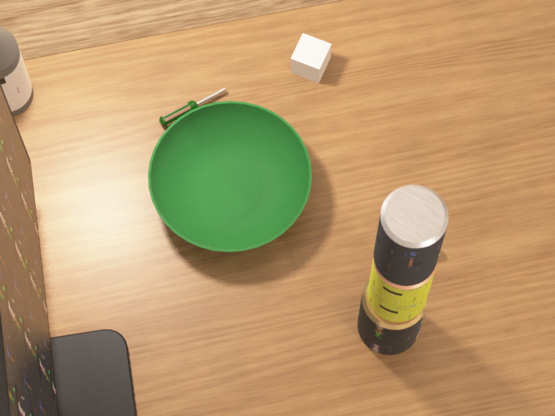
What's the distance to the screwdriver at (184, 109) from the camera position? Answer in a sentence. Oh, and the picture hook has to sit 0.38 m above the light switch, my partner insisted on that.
The z-distance from the camera to the screwdriver at (184, 109) is 1.85 m.
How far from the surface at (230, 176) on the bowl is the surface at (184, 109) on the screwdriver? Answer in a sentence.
The distance from the surface at (184, 109) on the screwdriver to the surface at (230, 176) on the bowl is 0.1 m.
